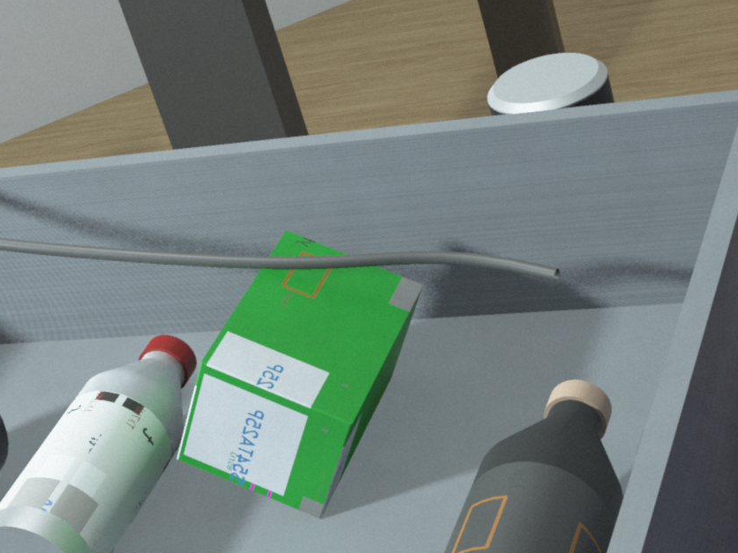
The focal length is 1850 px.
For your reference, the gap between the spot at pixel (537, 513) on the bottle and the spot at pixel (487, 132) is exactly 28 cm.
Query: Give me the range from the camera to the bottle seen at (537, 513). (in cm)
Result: 79.8
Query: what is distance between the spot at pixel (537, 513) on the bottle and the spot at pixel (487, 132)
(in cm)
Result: 28
